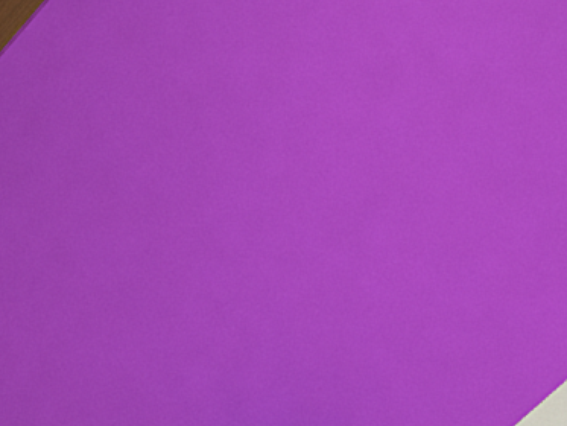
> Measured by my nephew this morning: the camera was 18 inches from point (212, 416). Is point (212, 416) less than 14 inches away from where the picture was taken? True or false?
false
